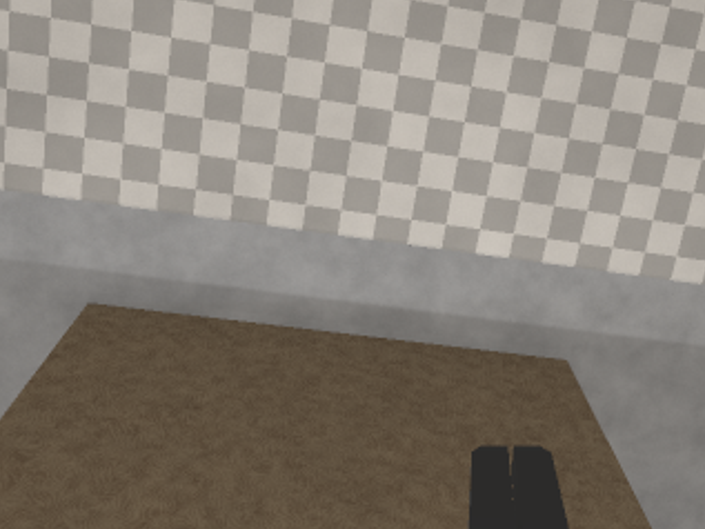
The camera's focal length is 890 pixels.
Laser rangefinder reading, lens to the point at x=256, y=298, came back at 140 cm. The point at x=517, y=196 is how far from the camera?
48.2 cm.
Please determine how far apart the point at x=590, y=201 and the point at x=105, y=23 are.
26.9 cm.
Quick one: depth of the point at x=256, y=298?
140 cm.
